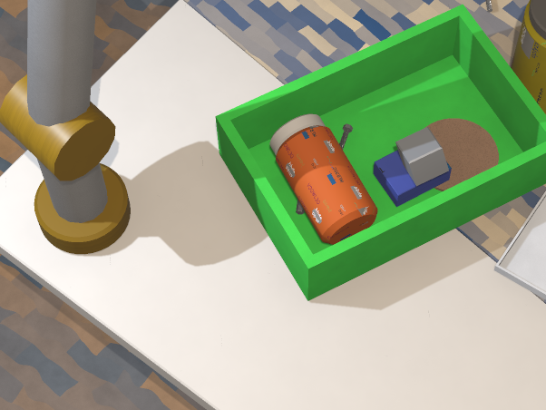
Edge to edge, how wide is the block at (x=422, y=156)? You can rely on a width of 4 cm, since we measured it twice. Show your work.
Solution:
Physical span ≈ 4.0 cm (from the question)
Answer: 4.0 cm
